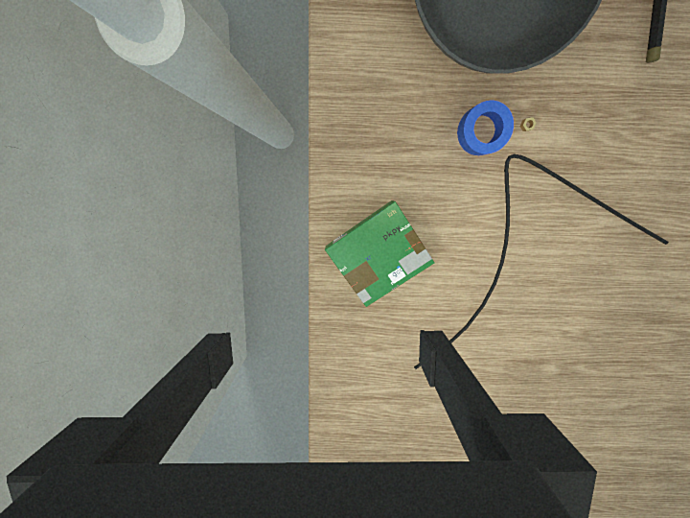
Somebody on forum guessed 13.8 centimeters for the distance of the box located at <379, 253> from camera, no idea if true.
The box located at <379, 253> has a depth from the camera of 34.4 centimeters.
